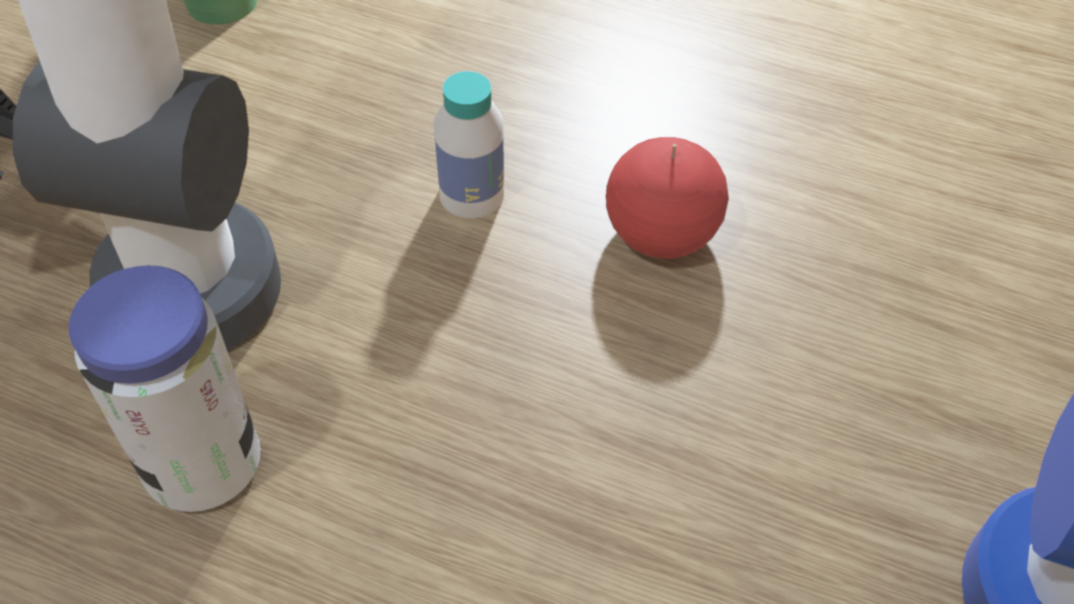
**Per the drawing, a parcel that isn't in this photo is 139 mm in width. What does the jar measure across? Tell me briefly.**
I'd put it at 64 mm.

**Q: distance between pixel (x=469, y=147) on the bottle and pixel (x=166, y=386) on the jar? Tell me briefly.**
It comes to 259 mm.

